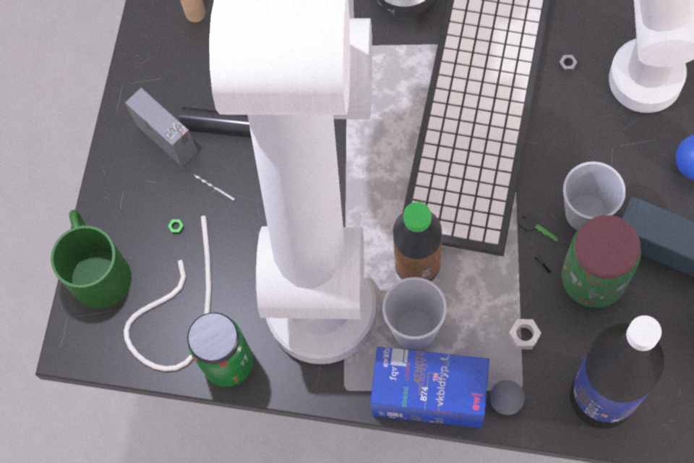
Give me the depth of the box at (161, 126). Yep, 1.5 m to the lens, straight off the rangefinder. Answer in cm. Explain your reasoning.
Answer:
Depth = 150.0 cm (as stated)
So the depth is 150.0 cm.
